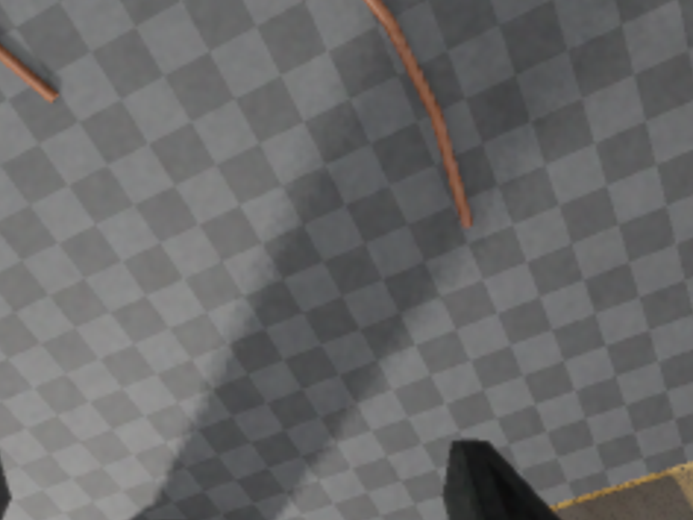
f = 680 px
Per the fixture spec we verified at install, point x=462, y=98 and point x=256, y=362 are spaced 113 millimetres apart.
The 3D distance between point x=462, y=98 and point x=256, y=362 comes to 113 millimetres.
